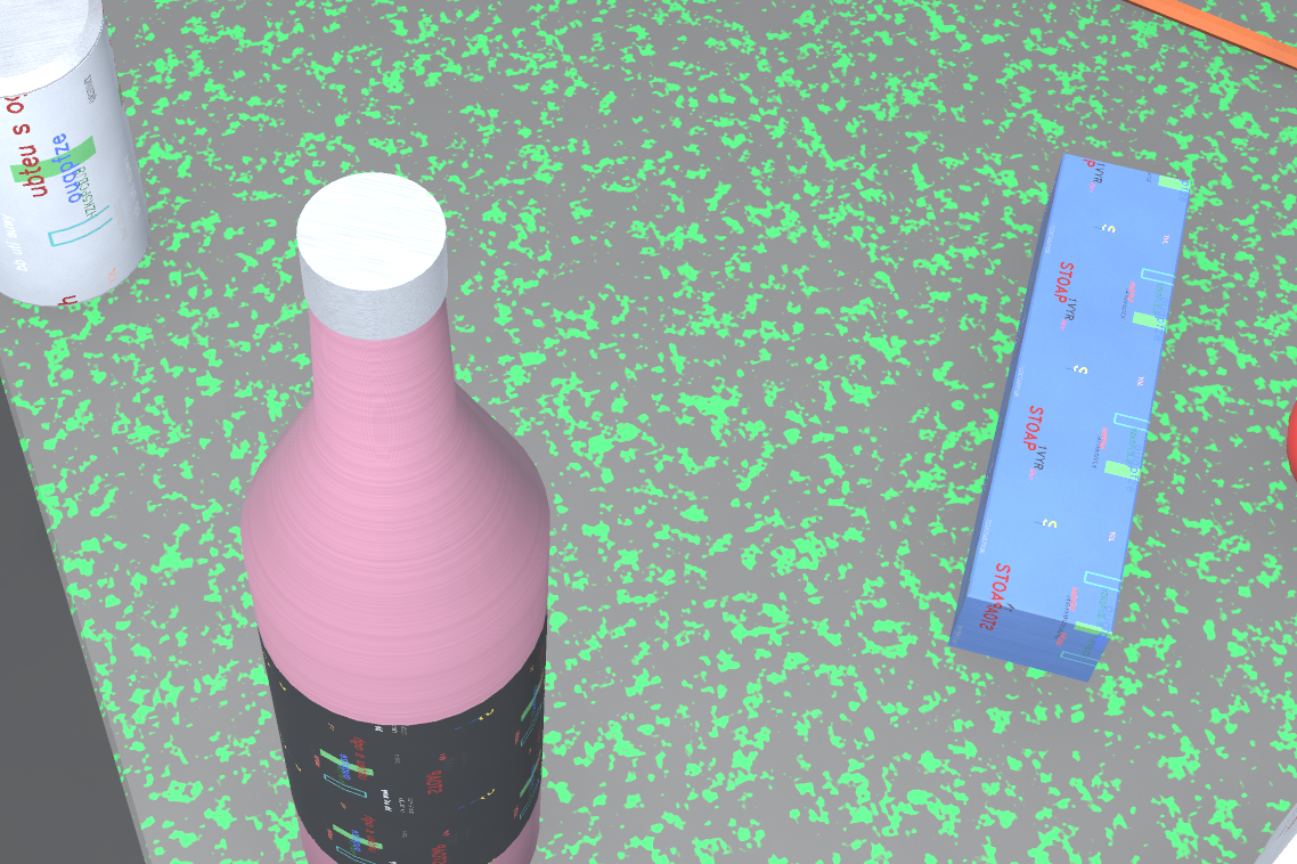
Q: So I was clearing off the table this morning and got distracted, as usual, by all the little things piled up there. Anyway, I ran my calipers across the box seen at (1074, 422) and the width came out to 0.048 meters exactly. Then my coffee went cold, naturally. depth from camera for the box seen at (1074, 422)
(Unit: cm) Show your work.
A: Actual size = 4.8 cm (from the question)
Opposite edges: (1001, 401), (1146, 433)
Size in the image = sqrt((1146 - 1001)**2 + (433 - 401)**2) = 148 px
Focal length ~ 2170 px
Depth = focal length * actual size / size in the image = 2170 * 4.8 / 148 = 70.4 cm
